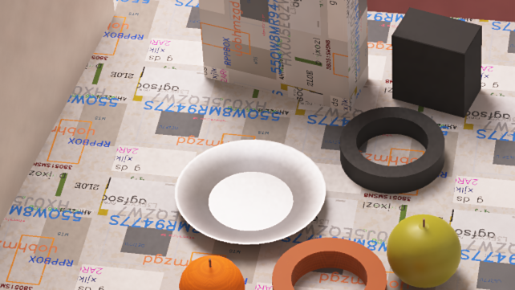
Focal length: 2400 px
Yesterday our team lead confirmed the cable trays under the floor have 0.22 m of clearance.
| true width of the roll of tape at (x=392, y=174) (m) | 0.11 |
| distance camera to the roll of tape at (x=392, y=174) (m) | 2.51 |
